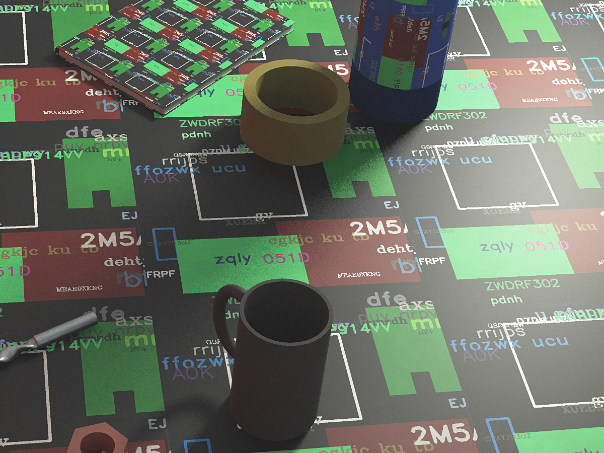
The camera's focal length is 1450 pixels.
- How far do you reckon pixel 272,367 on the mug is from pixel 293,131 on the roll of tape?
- 12.7 inches
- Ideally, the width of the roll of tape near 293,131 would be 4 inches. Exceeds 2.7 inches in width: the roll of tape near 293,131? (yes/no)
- yes
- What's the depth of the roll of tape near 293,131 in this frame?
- 50.5 inches
